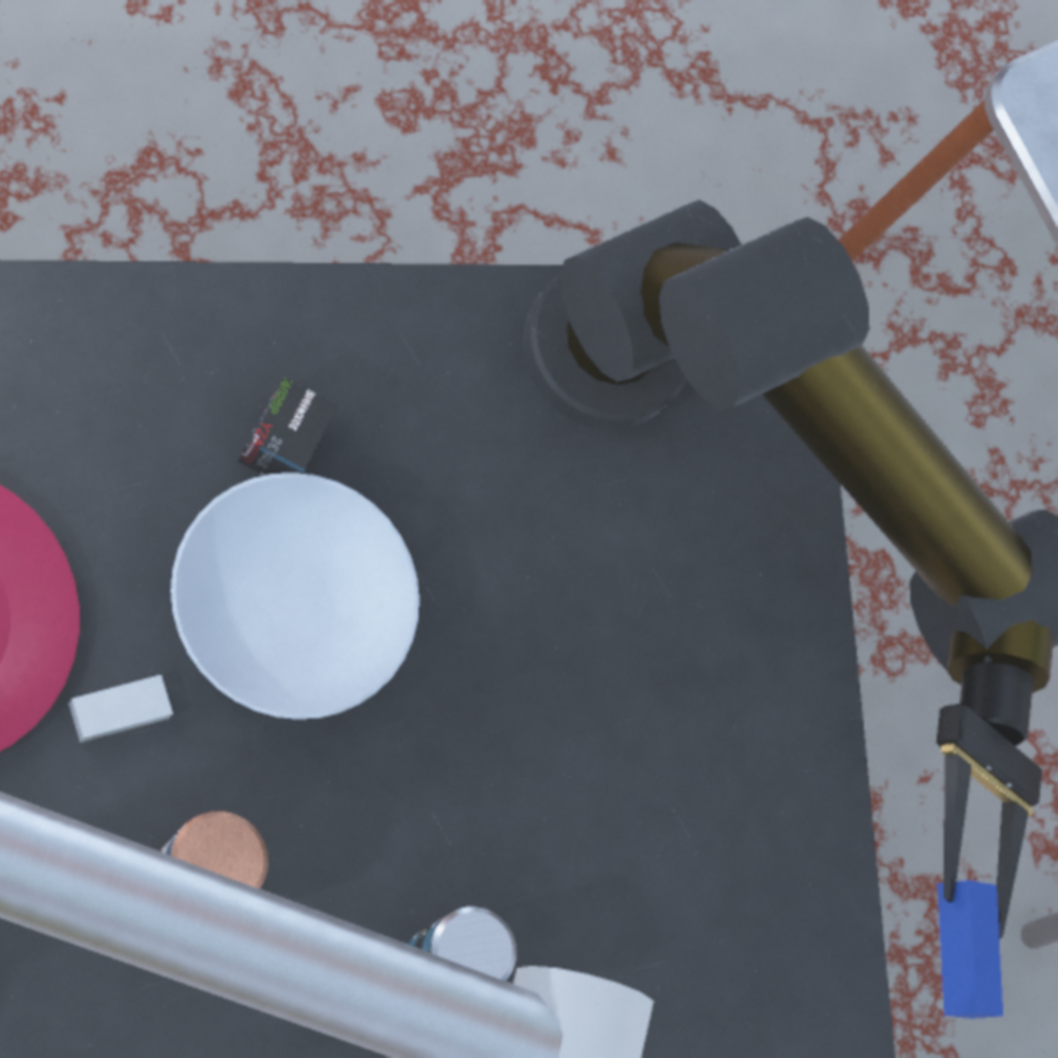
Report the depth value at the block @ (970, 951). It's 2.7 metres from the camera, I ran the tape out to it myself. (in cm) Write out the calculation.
Distance from the camera ≈ 270.0 cm (your figure)
So the depth is 270.0 cm.
